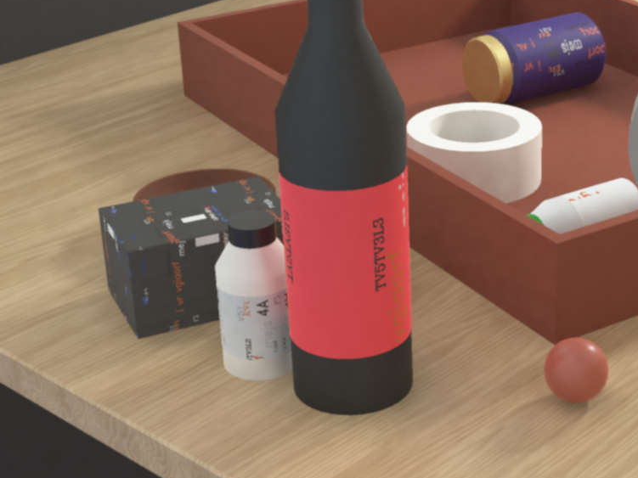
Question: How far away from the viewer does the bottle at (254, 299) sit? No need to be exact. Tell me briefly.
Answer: 89cm.

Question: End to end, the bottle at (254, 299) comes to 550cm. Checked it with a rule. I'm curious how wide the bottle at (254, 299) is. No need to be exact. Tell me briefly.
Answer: 4cm, roughly.

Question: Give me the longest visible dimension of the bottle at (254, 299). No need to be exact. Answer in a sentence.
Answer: 550cm can't be right. It looks like about 11cm.

